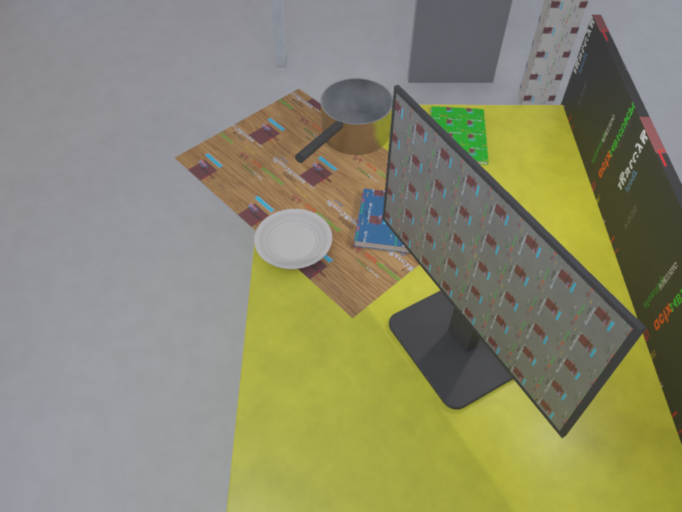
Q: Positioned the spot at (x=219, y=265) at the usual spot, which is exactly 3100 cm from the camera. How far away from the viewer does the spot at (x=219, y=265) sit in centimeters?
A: It looks closer to 205.9 cm, so I'd double-check that 3100 cm.
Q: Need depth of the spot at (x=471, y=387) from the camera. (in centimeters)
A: 109.7 cm
